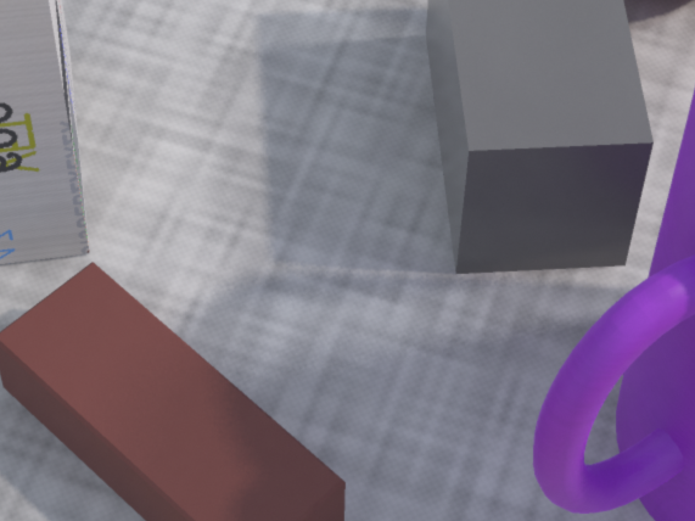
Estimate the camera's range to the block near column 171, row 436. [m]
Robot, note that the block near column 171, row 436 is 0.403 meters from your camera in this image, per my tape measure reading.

0.403 meters

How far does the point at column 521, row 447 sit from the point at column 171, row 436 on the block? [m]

0.08 meters

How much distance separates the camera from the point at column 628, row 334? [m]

0.333 meters

